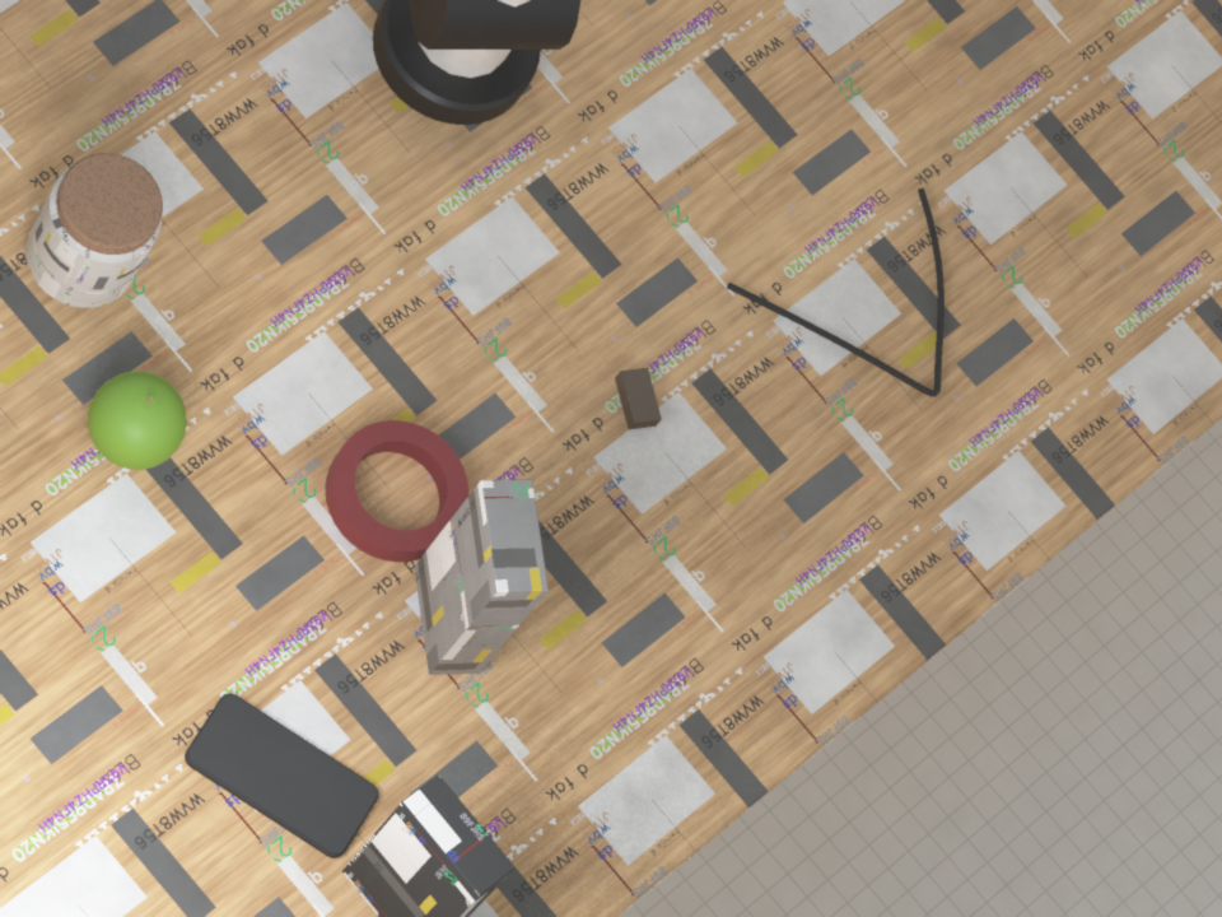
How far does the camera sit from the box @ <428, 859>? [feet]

About 12.7 ft.

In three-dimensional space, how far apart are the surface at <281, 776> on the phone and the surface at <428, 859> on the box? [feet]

About 0.6 ft.

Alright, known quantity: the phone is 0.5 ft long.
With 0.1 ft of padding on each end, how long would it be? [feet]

0.7 ft.

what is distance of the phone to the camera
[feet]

About 14 ft.

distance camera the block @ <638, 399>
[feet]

About 14.8 ft.

